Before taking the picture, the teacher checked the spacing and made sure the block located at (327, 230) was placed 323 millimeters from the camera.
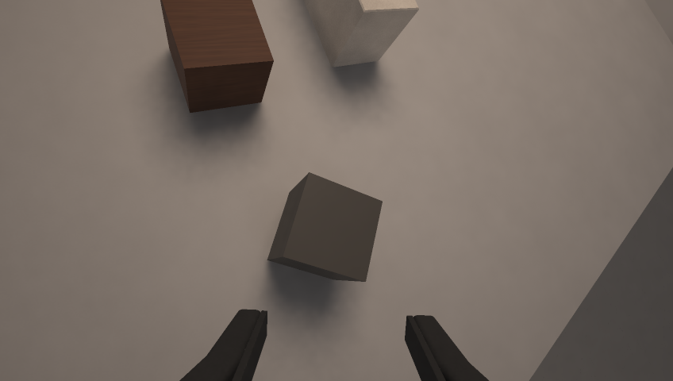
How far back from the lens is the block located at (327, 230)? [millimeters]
323
